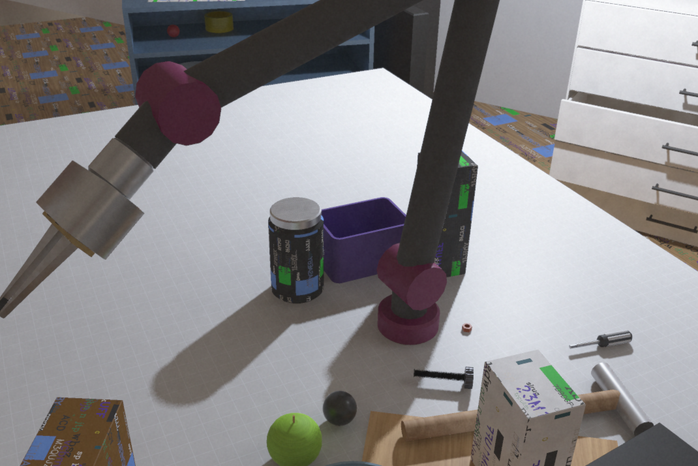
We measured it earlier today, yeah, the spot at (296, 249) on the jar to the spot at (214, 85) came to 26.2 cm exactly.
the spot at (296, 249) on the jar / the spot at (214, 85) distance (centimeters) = 26.2
